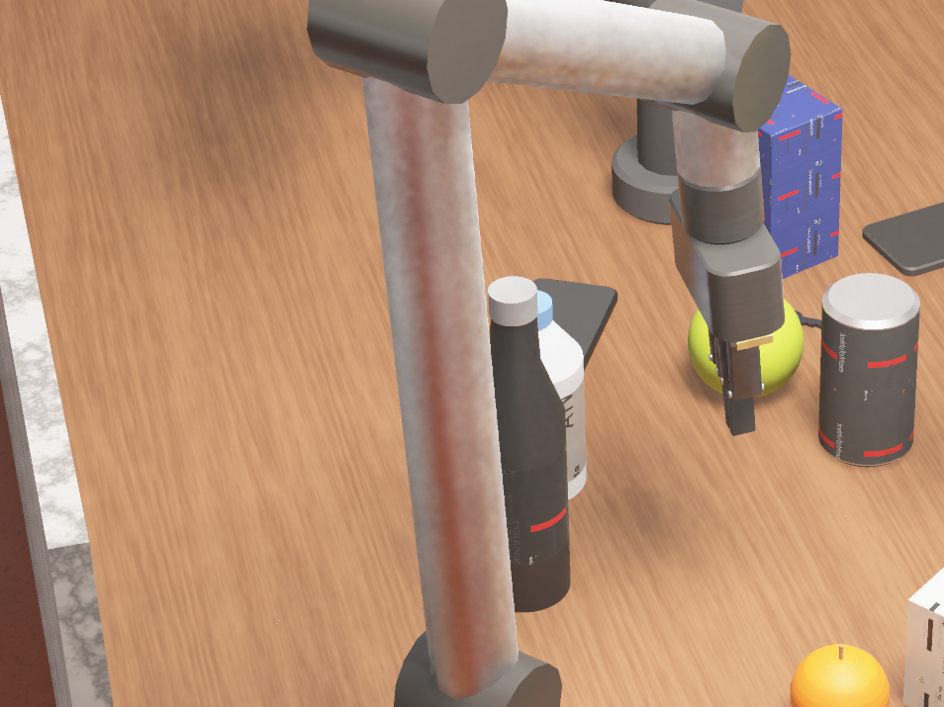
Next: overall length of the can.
0.4 ft
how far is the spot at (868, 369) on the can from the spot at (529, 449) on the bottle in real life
0.9 ft
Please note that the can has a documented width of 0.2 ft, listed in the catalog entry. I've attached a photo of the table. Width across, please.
0.2 ft
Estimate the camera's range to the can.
6.1 ft
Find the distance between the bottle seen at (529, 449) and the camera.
5.6 ft
